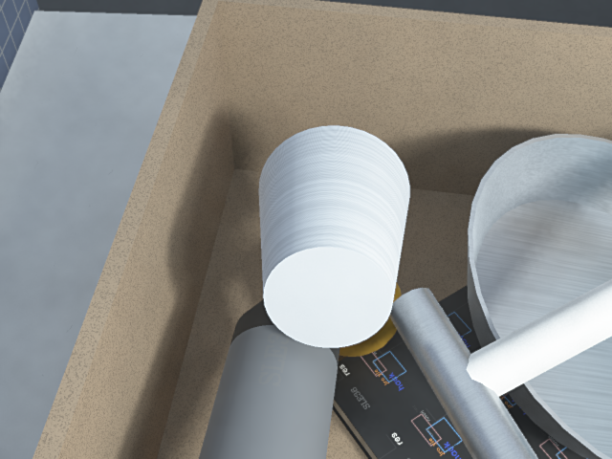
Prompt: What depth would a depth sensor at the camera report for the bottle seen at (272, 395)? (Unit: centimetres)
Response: About 36.7 cm.

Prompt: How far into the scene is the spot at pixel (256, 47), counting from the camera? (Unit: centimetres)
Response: About 53.2 cm.

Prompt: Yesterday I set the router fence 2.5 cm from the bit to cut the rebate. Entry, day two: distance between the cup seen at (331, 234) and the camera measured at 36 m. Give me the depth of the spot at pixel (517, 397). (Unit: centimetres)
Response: About 42.4 cm.

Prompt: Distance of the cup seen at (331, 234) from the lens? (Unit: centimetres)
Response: About 35.7 cm, going by the photo. Is 36 m a typo?

